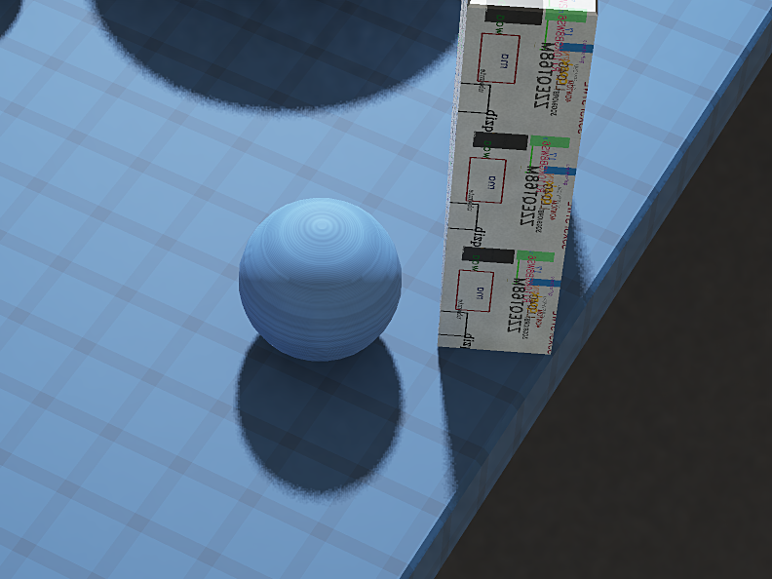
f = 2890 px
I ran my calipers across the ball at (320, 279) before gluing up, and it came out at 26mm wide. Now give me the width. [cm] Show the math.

Physical span ~ 2.6 cm, as given
There's nothing to calculate: the width is 2.6 cm.
